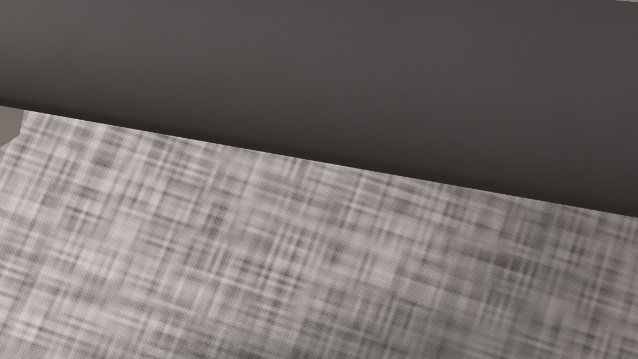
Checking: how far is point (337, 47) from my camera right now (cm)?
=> 42.1
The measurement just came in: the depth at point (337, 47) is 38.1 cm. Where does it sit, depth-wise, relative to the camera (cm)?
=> 38.1
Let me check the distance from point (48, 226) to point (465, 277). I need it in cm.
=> 16
